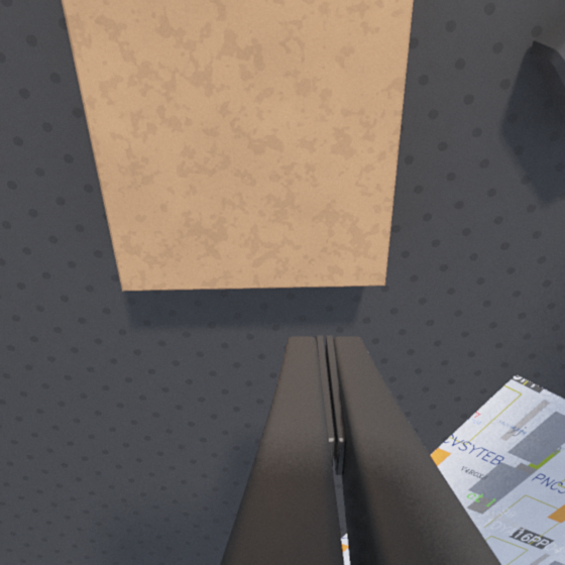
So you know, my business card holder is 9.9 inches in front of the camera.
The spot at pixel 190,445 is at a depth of 10.8 inches.
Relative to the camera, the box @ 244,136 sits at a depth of 6.5 inches.
